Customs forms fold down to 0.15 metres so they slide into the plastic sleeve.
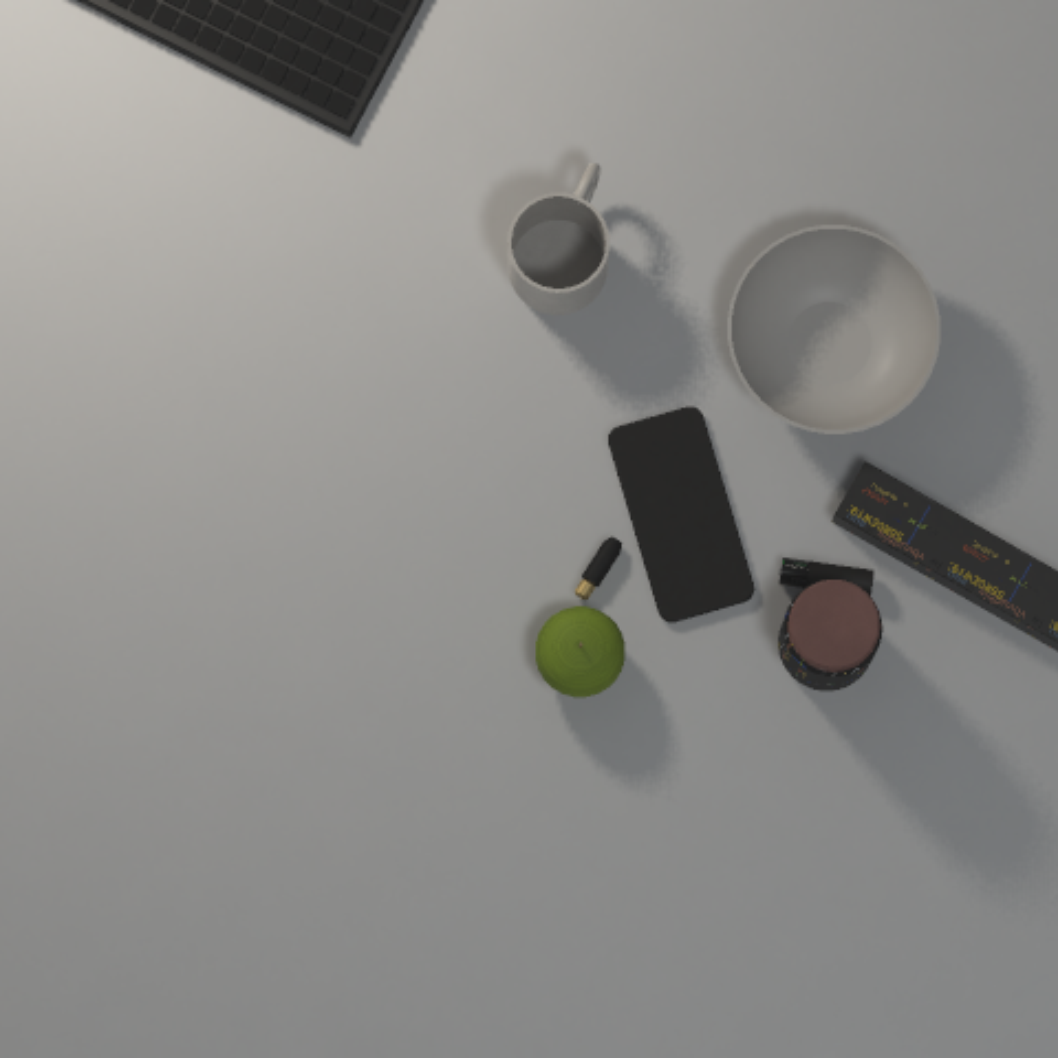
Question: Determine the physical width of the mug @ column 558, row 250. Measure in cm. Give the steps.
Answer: Depth ≈ 382.5 cm
Edge pixels: (508, 239), (609, 239)
Span in pixels = 609 − 508 = 101 px
Focal length ≈ 4980 px
True span = depth × span in pixels ÷ focal length = 382.5 × 101 ÷ 4980 = 7.8 cm
